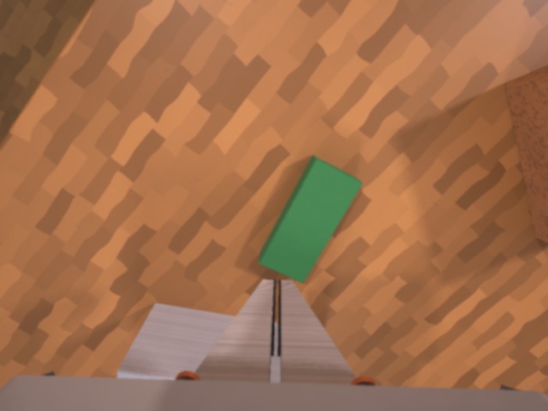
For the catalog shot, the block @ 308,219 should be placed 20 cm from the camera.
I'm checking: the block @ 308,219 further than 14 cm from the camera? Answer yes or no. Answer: Yes
